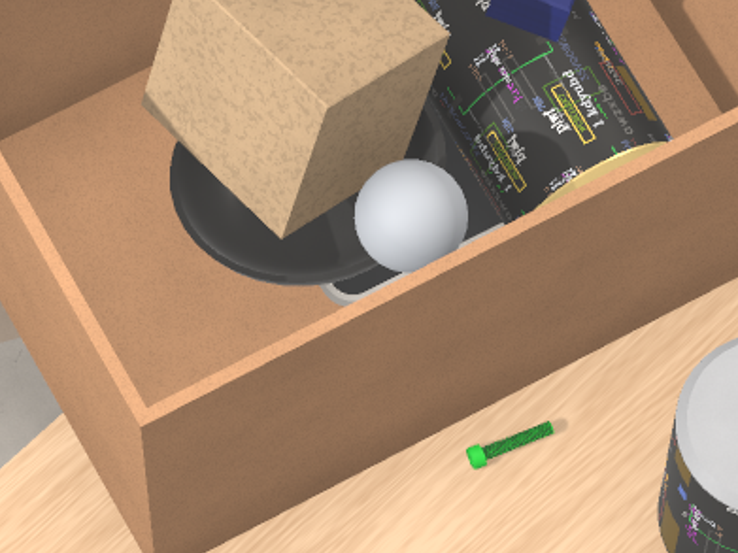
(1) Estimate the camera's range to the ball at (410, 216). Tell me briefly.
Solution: Close to 1.76 metres.
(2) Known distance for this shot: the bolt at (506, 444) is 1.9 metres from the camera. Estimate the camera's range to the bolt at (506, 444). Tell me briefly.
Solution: 1.9 metres, as you mentioned.
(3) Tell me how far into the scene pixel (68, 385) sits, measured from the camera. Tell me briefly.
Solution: The camera is 1.86 metres from pixel (68, 385).
